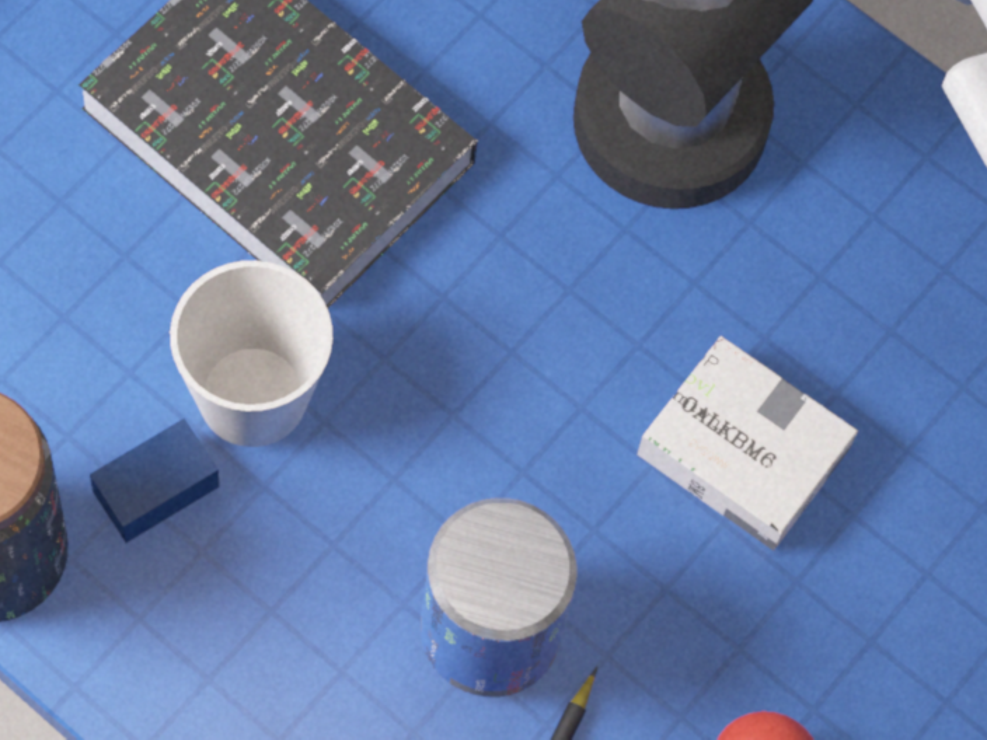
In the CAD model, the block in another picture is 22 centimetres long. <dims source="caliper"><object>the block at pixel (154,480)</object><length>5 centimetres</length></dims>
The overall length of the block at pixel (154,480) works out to 5 centimetres.
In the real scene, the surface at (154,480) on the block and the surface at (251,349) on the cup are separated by 8 centimetres, point to point.
